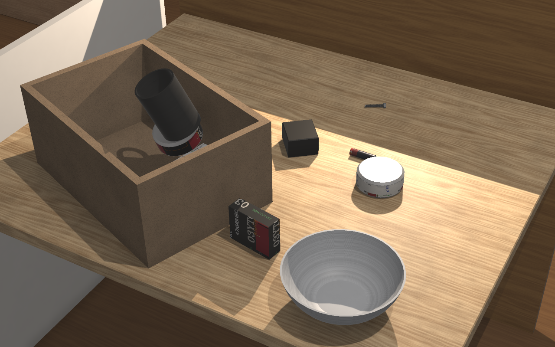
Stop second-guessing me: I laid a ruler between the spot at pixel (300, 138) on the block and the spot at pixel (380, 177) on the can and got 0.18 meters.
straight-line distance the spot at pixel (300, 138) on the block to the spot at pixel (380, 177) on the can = 0.18 meters
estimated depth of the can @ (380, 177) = 1.51 meters
